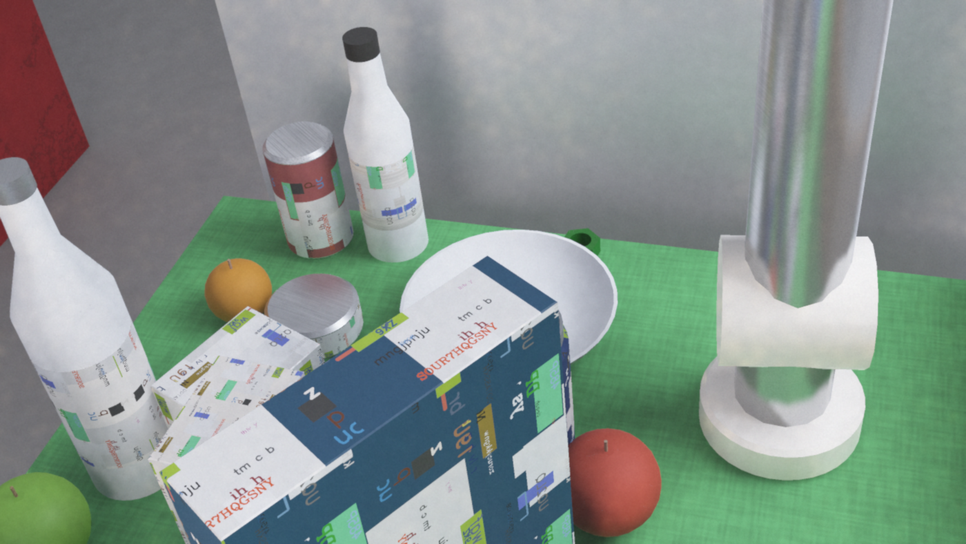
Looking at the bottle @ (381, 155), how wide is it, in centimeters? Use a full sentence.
Width-wise, the bottle @ (381, 155) comes in at 6 cm.
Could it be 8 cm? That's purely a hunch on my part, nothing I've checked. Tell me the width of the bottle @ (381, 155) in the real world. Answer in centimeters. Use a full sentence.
Measured across, the bottle @ (381, 155) comes to 6 cm.
